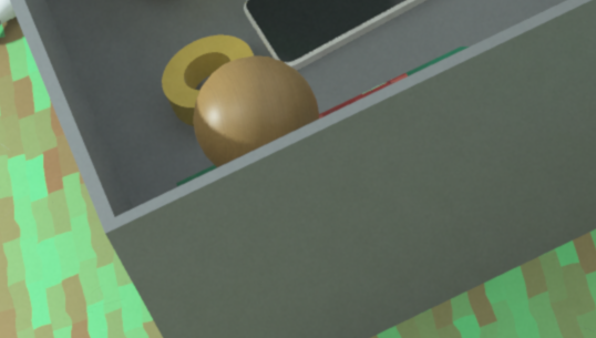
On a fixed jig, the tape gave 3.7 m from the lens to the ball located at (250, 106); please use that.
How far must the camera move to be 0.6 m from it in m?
3.1 m
